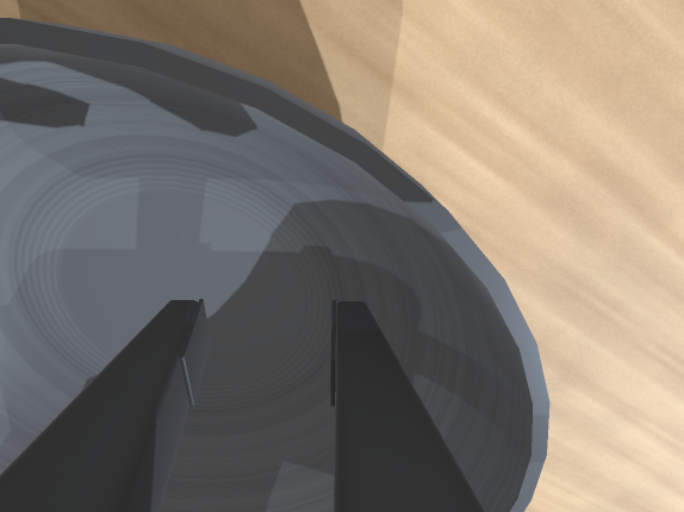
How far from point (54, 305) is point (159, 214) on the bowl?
Around 4.8 cm, point to point.

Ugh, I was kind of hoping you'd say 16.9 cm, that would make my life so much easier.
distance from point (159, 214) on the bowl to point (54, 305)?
It comes to 4.8 cm.

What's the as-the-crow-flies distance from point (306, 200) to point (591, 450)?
approx 14.8 cm

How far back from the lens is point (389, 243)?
Maybe 12.4 cm.

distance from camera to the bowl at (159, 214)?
About 14 cm.

